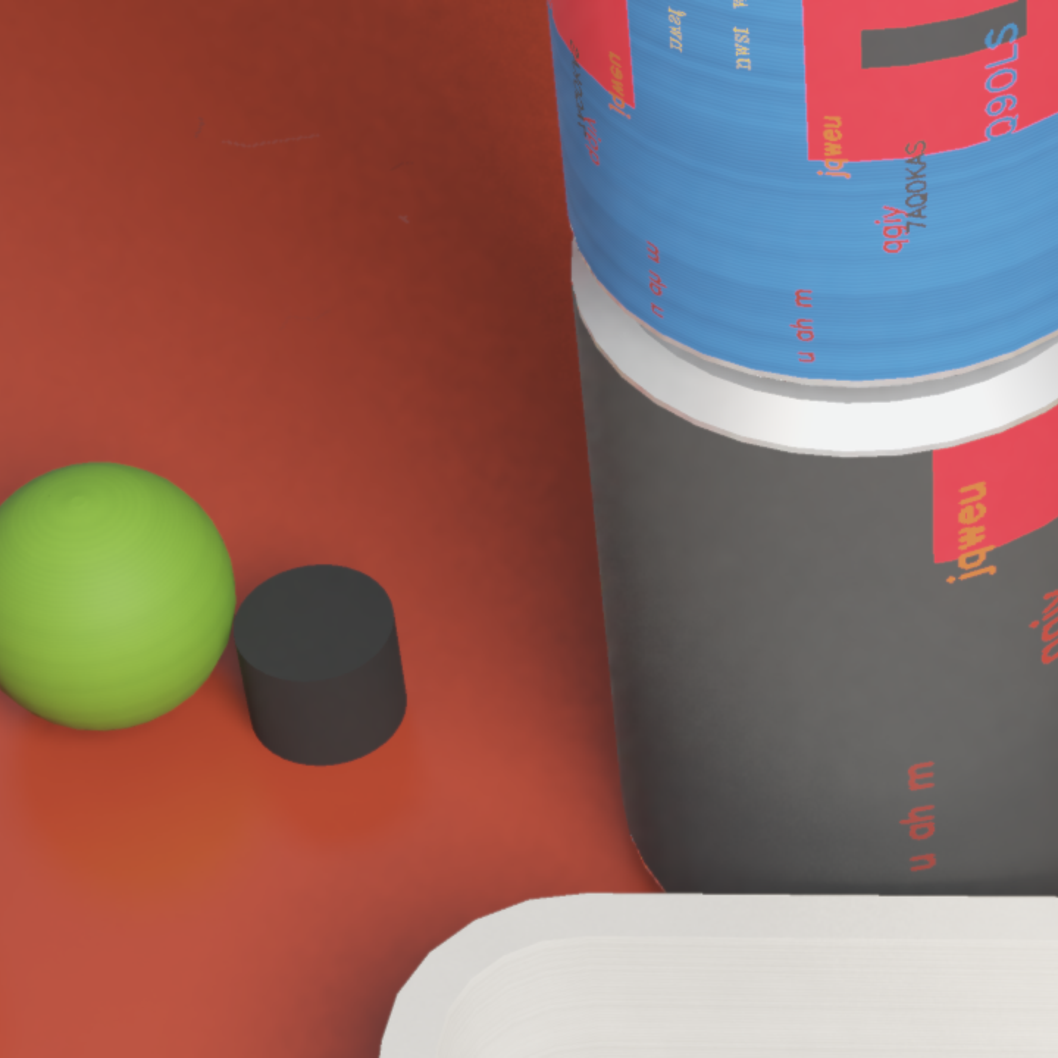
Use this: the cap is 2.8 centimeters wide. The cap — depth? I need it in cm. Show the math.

True size = 2.8 cm (from the question)
Edges: (242, 678), (399, 652)
Apparent size = √((399 − 242)² + (678 − 652)²) = 159 px
Focal length ≈ 3840 px
Distance = focal length × true size ÷ apparent size = 3840 × 2.8 ÷ 159 = 67.6 cm
